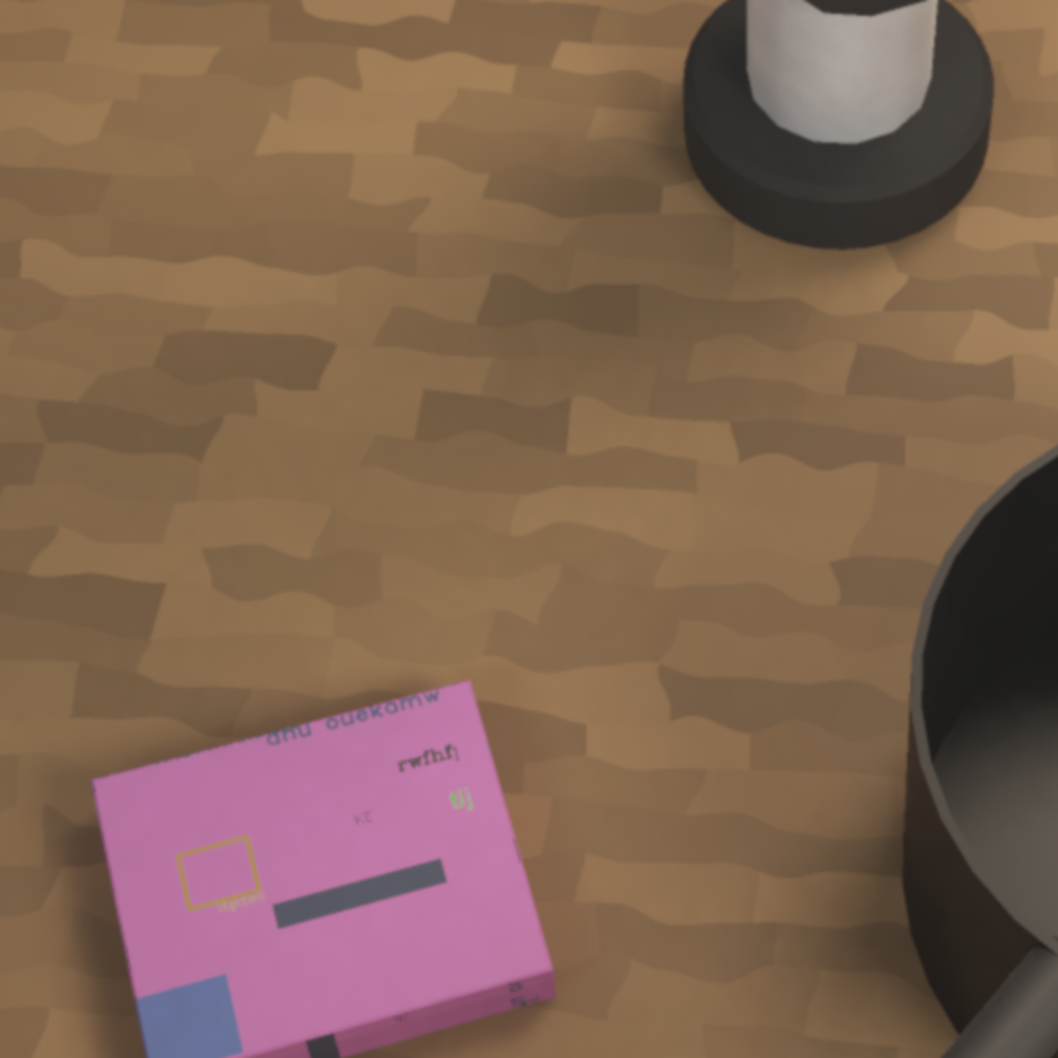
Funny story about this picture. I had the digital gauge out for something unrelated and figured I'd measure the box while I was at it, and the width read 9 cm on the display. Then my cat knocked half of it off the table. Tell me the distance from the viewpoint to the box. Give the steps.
Physical span ≈ 9.0 cm, as given
Endpoints: (125, 945), (513, 834)
Span in pixels = √((513 − 125)² + (945 − 834)²) = 404 px
Focal length ≈ 2900 px
Distance = focal length × physical span ÷ span in pixels = 2900 × 9.0 ÷ 404 = 64.6 cm
